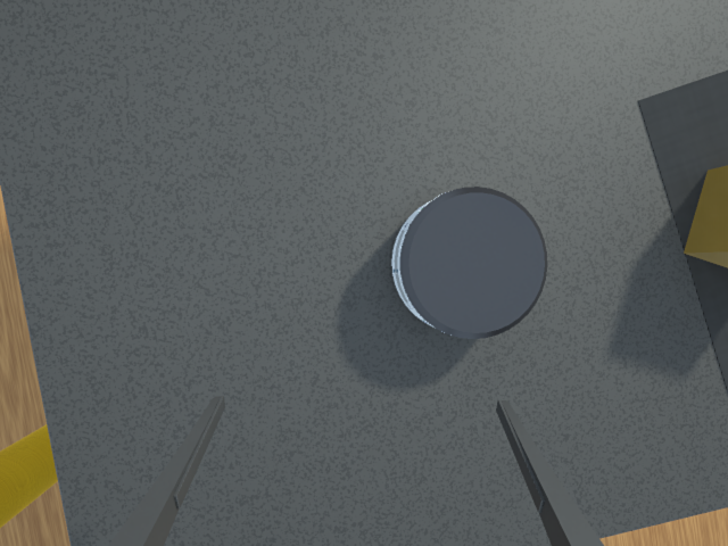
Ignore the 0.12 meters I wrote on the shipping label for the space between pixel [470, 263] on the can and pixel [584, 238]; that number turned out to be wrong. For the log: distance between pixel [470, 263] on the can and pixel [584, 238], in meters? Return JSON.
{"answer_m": 0.098}
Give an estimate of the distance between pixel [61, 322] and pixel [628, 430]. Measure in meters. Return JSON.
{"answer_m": 0.362}
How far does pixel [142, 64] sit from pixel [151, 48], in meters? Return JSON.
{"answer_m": 0.011}
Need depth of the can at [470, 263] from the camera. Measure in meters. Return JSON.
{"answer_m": 0.218}
